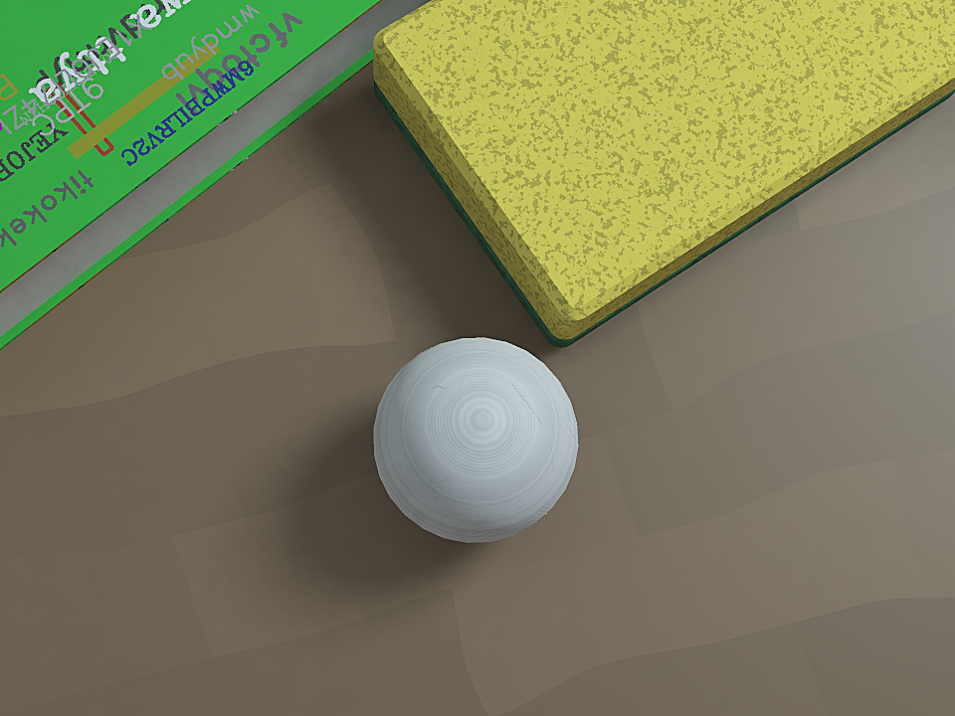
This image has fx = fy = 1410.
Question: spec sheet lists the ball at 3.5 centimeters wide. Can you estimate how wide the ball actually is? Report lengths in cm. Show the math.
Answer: Actual size = 3.5 cm, as given
Answer: 3.5 cm
